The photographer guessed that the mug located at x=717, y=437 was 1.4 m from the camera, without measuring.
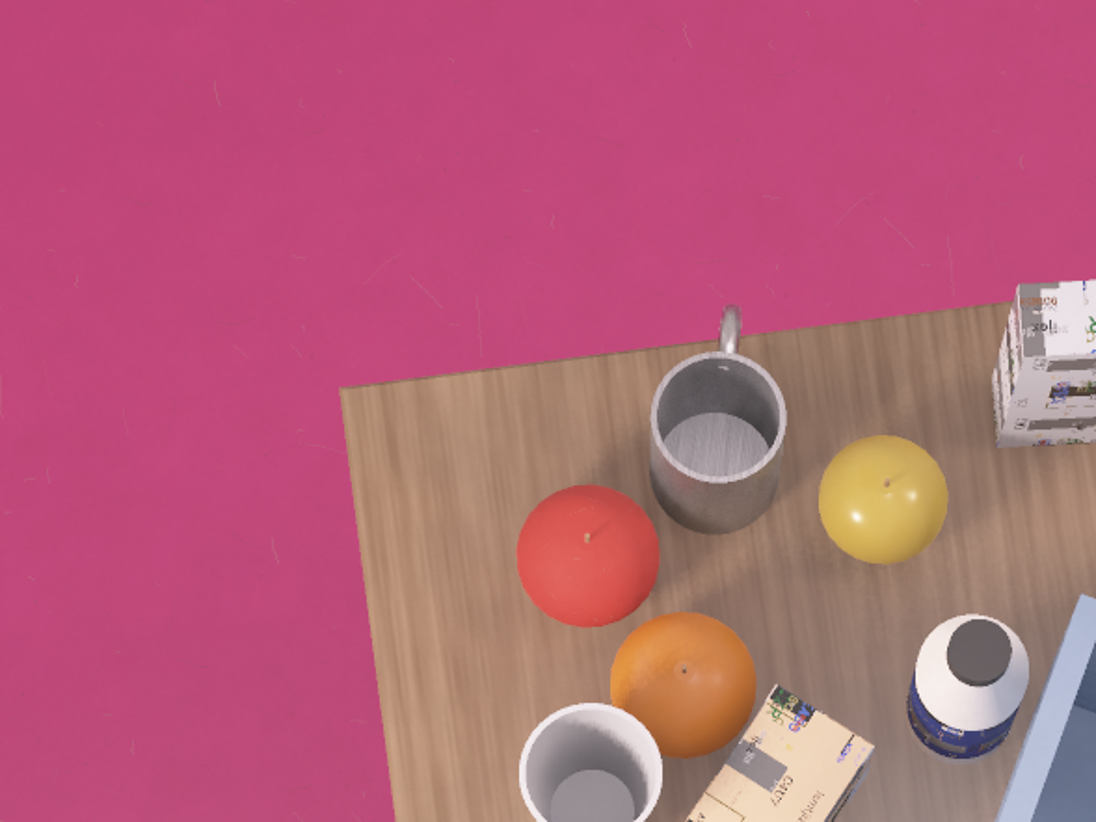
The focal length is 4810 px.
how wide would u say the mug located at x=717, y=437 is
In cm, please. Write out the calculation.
Distance from the camera ~ 236.4 cm
Edge pixels: (651, 415), (783, 422)
Span in pixels = sqrt((783 - 651)**2 + (422 - 415)**2) = 132 px
Real span = distance from the camera * span in pixels / focal length = 236.4 * 132 / 4810 = 6.5 cm
